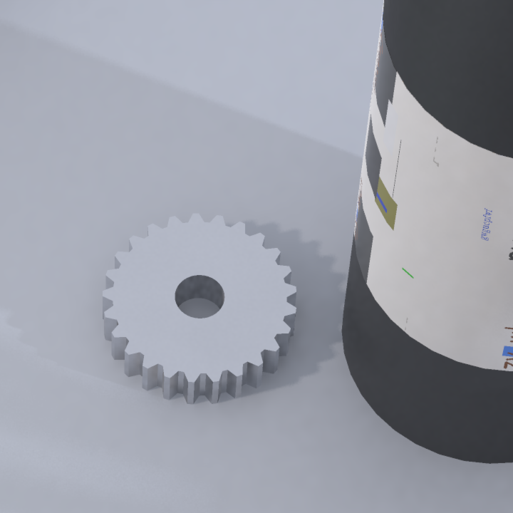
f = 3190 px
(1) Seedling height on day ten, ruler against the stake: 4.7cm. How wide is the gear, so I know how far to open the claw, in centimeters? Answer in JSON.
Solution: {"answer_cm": 4}
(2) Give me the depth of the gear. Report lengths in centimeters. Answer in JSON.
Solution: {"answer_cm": 65.5}
